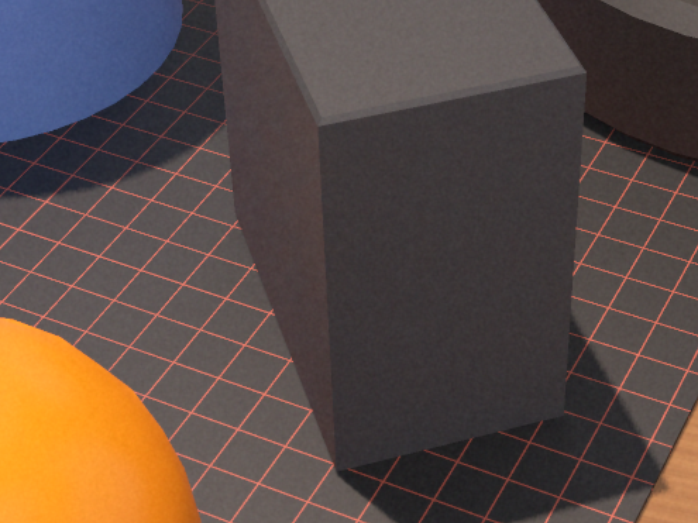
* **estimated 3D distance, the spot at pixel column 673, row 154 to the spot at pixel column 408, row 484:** 9.9 cm
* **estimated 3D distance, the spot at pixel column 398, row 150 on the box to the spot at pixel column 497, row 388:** 5.5 cm
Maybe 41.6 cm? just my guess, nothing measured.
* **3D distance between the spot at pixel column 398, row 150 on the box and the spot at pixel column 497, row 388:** 5.5 cm
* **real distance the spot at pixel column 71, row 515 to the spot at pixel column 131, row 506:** 0.9 cm
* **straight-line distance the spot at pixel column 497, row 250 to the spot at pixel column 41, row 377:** 7.7 cm
